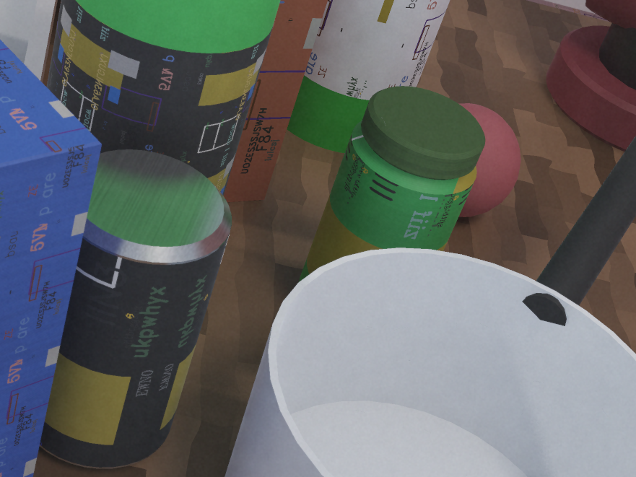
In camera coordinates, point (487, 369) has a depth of 21.7 inches.
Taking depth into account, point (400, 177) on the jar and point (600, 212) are 3.9 inches apart.
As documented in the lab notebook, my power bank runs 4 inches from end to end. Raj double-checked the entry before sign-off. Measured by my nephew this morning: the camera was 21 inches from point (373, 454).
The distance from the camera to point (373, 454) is 21 inches.
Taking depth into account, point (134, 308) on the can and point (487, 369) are 7.2 inches apart.
